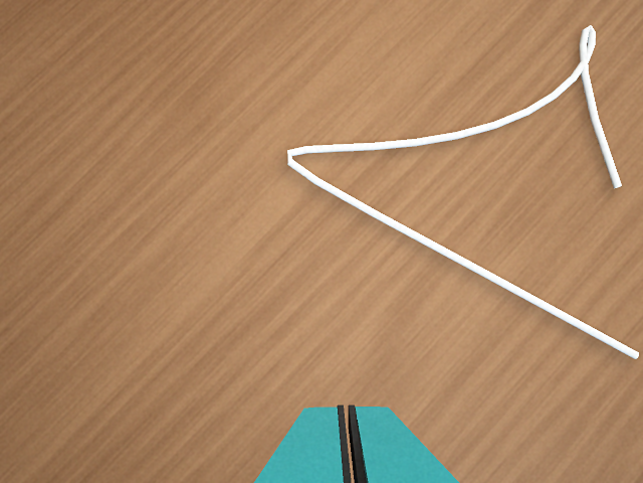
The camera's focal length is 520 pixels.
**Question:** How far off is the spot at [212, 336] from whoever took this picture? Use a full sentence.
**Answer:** The spot at [212, 336] has a depth from the camera of 22.9 centimeters.

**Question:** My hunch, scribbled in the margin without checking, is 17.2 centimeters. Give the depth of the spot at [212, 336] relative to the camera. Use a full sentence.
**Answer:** Relative to the camera, the spot at [212, 336] sits at a depth of 22.9 centimeters.

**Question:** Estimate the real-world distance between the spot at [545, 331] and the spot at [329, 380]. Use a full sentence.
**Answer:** The vector from the spot at [545, 331] to the spot at [329, 380] has a length of 9.9 centimeters.

